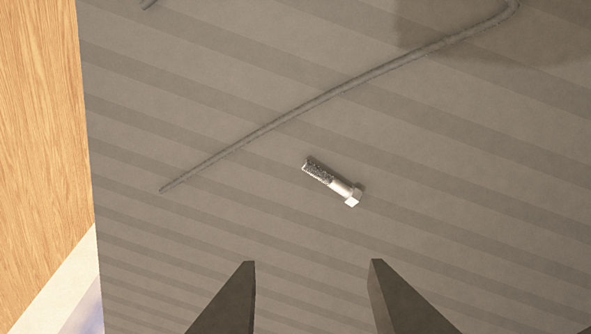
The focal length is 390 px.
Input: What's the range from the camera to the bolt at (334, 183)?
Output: ~38.7 cm.
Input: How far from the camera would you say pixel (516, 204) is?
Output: ~37.8 cm.
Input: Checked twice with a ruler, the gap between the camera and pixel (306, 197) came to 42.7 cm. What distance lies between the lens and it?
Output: 42.7 cm.
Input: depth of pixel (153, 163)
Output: ~43.9 cm.
